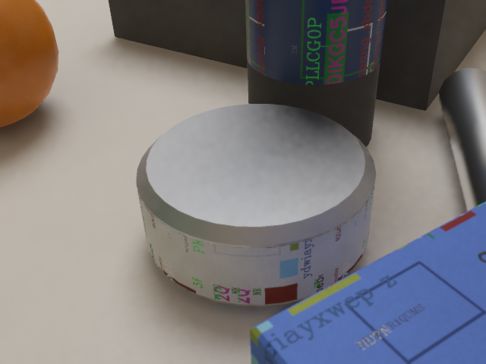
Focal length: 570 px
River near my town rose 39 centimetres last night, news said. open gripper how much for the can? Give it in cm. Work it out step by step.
Depth ≈ 19.0 cm
Opposite edges: (140, 205), (372, 205)
Apparent span = 372 − 140 = 232 px
Real span = depth × apparent span ÷ focal length = 19.0 × 232 ÷ 570 = 7.7 cm
